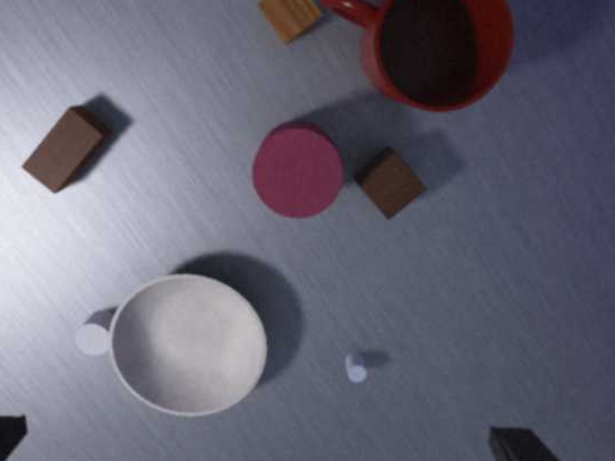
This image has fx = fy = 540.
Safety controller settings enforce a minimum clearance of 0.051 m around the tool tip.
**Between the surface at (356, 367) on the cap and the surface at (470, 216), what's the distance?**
0.156 m

